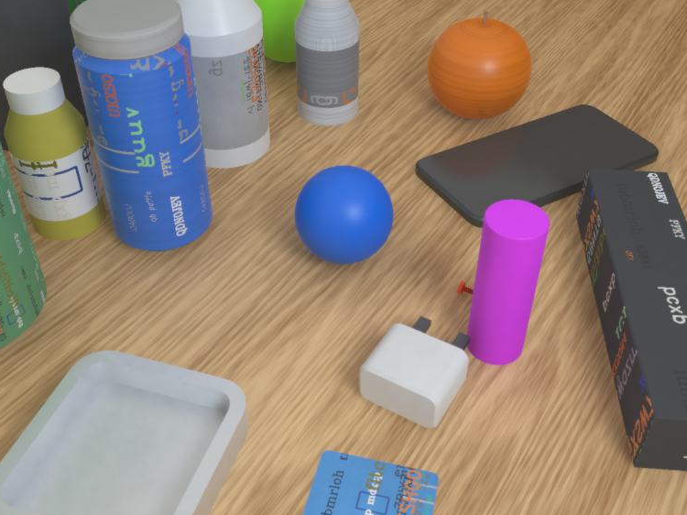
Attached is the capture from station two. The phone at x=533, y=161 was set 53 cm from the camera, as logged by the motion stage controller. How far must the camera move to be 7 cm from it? 46 cm
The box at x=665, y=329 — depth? 37.6 cm
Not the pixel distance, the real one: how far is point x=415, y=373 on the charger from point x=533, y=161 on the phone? 21.9 cm
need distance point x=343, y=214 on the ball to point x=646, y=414 17.8 cm
